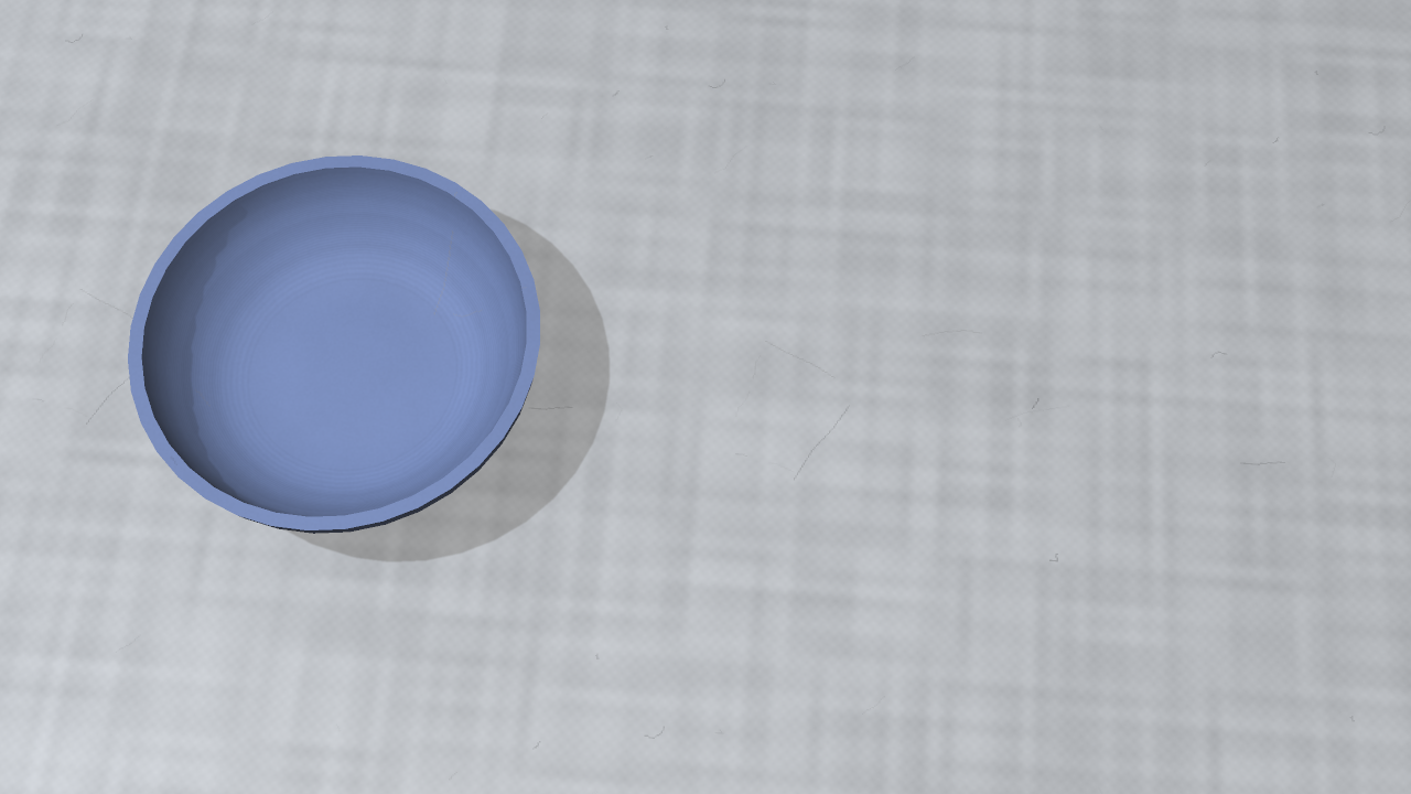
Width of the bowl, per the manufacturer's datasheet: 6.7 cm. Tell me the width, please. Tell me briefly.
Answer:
Using the given value, 6.7 cm.
